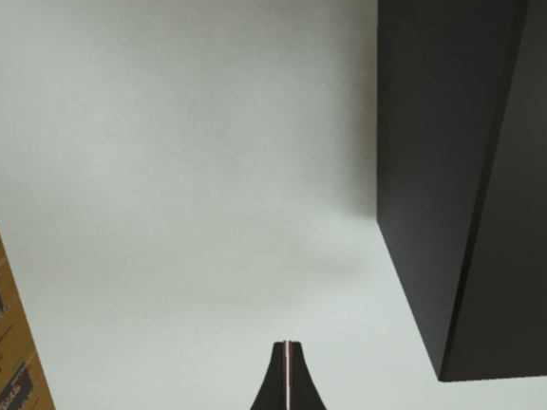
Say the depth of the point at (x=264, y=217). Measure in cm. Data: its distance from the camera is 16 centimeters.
16 centimeters
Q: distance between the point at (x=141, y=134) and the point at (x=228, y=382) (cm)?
19.9 centimeters
